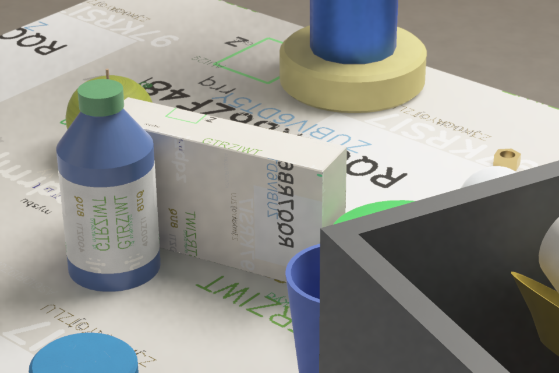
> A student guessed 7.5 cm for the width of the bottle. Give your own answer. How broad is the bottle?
6.4 cm
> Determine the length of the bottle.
14.7 cm
